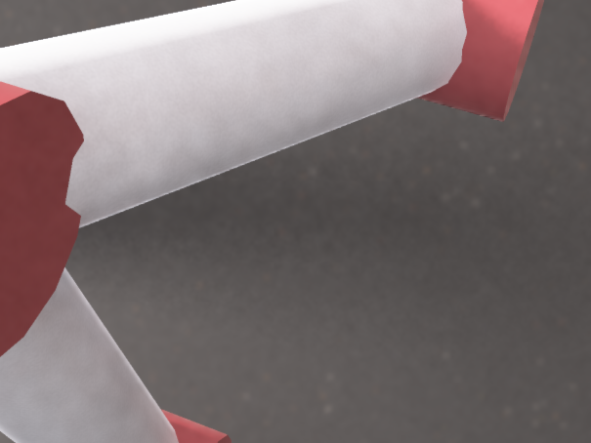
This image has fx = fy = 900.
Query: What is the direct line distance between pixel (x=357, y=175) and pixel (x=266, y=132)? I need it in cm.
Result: ~37.9 centimeters
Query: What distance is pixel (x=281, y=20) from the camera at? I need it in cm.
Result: ~22.1 centimeters
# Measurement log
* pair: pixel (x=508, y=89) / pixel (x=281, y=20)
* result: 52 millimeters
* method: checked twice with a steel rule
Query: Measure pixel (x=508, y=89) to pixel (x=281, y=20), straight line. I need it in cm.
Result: 5.2 centimeters
